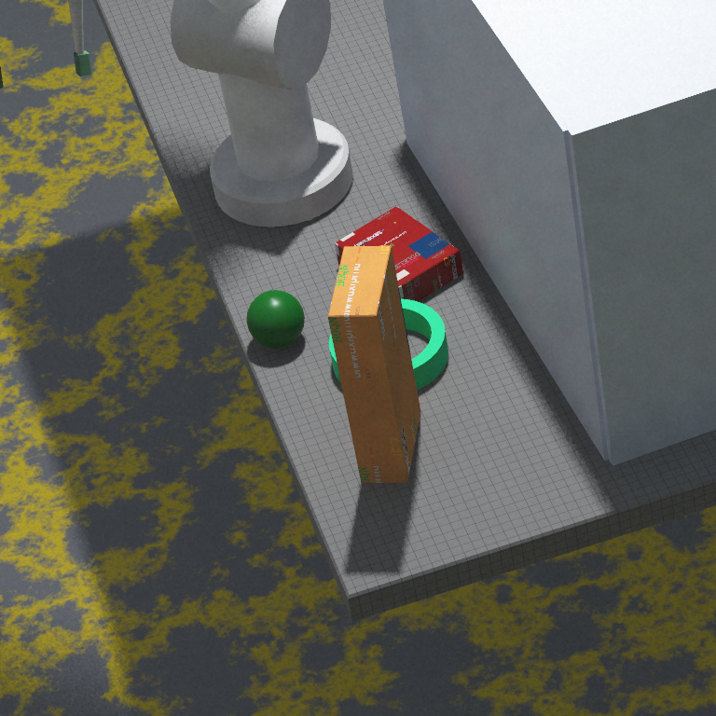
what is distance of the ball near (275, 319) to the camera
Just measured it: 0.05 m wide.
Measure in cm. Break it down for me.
Physical size ~ 5.0 cm (your figure)
Edge pixels: (255, 298), (295, 338)
Size in the image = sqrt((295 - 255)**2 + (338 - 298)**2) = 57 px
Focal length ~ 3040 px
Depth = focal length * physical size / size in the image = 3040 * 5.0 / 57 = 266.7 cm
